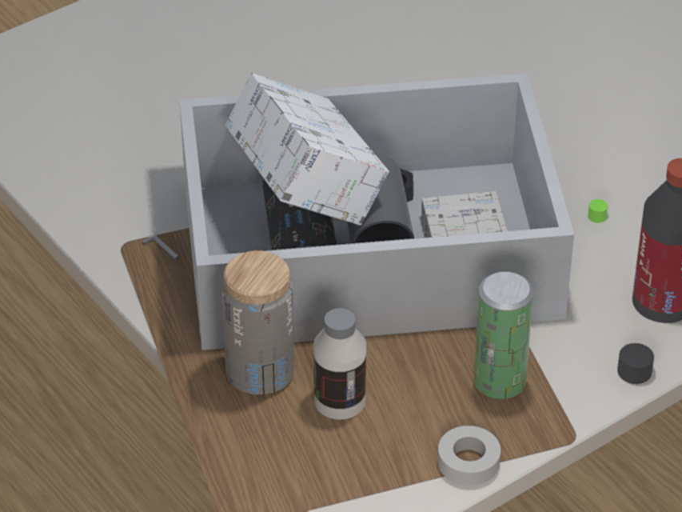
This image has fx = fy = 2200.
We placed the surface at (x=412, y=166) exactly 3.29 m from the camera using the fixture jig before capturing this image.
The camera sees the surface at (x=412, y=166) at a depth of 3.29 m.
